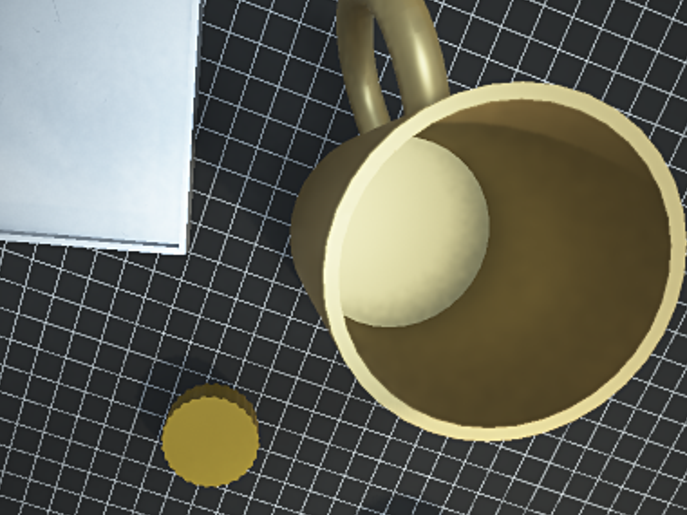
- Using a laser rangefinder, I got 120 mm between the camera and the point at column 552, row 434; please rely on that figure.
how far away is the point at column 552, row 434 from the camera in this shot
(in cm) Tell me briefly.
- That's 12 cm.
